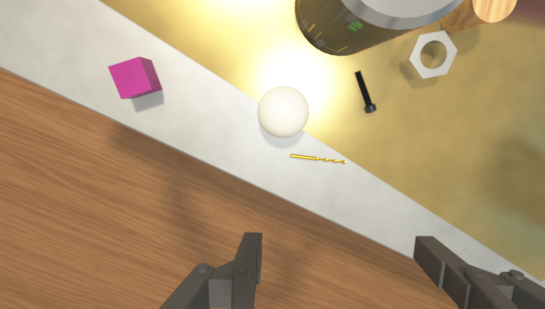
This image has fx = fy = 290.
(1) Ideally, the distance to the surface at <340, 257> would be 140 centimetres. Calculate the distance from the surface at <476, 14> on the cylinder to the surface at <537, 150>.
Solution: 14.7 centimetres
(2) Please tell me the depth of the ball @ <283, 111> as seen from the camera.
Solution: 20.3 centimetres
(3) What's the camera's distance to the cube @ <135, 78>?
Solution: 21.1 centimetres
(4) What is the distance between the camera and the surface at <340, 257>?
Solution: 116.3 centimetres
